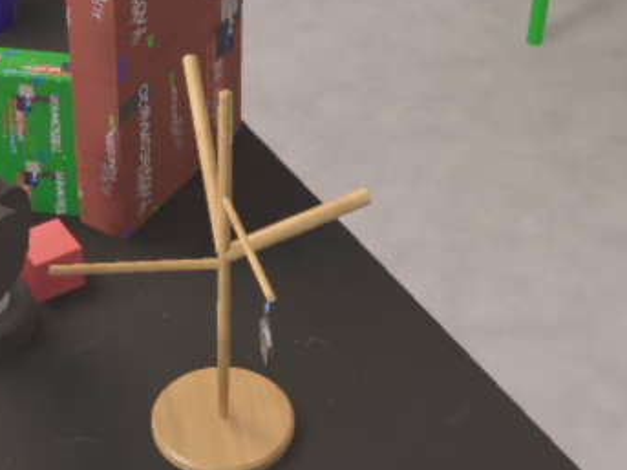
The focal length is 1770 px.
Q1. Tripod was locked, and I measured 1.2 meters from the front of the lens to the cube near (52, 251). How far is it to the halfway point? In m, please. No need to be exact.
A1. 0.6

